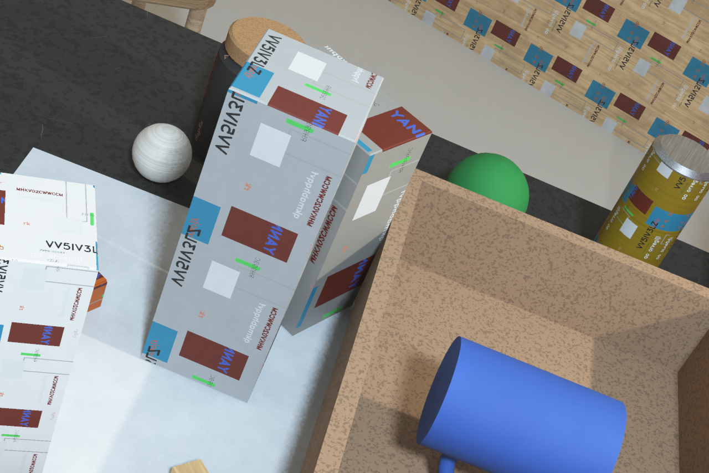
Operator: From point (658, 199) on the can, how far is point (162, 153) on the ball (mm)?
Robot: Roughly 364 millimeters in a straight line.
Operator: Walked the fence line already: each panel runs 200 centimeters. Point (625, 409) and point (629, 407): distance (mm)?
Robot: Somewhere around 170 millimeters.
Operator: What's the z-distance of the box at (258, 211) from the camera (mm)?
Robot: 682 millimeters from the camera.
